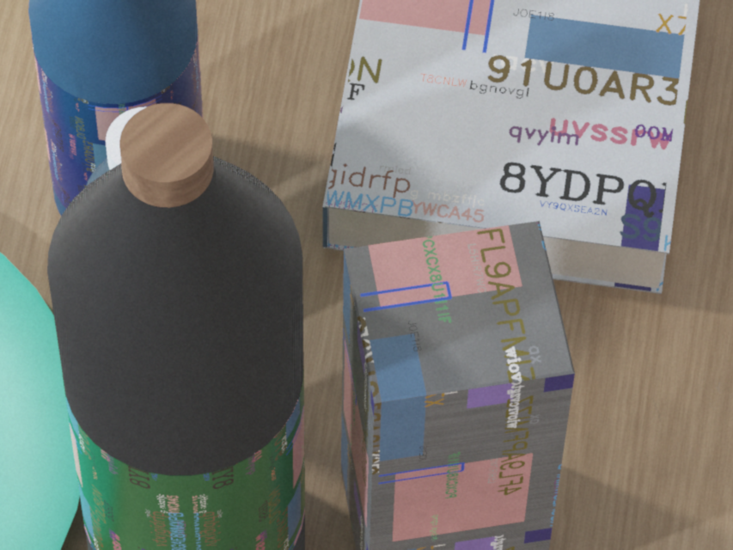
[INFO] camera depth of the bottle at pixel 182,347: 43.2 inches
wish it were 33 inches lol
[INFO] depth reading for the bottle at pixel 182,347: 43.2 inches
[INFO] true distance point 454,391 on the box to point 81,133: 9.4 inches
